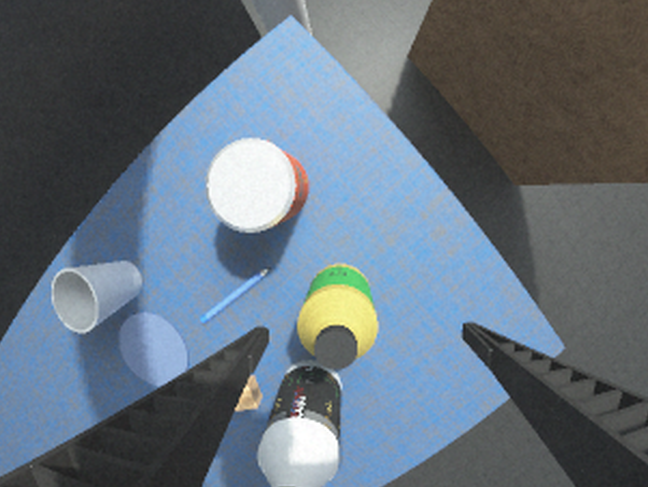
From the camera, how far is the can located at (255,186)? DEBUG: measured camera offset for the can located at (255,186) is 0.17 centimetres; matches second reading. I think there's been a mix-up: it looks like 28.2 centimetres, not 0.17 centimetres.
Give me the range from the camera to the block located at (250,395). Approx. 39.5 centimetres.
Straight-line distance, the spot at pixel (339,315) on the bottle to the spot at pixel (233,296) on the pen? Approx. 16.9 centimetres.
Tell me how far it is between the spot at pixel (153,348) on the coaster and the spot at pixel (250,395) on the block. Approx. 13.7 centimetres.
